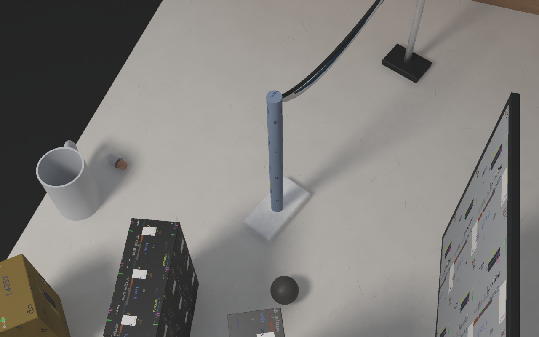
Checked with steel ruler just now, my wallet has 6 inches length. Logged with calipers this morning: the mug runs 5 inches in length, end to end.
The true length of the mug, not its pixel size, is 5 inches.
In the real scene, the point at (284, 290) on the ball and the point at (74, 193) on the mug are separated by 14 inches, point to point.
